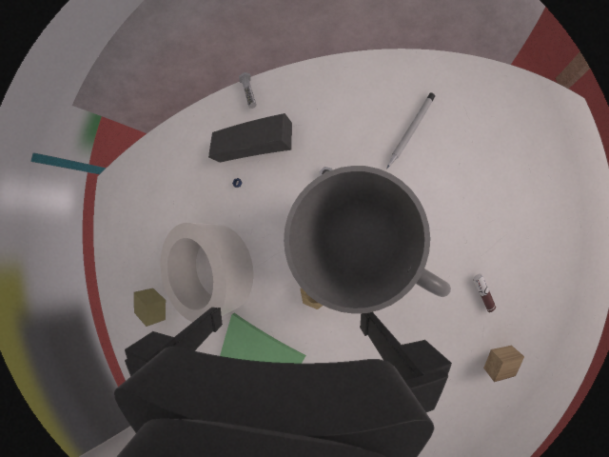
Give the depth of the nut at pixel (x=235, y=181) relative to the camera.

About 0.219 m.

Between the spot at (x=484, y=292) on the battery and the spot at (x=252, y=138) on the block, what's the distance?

About 0.277 m.

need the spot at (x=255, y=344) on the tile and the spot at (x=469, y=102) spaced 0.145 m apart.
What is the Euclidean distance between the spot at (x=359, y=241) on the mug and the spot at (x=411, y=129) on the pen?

About 0.121 m.

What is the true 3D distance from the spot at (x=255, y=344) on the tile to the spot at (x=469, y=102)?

About 0.372 m.

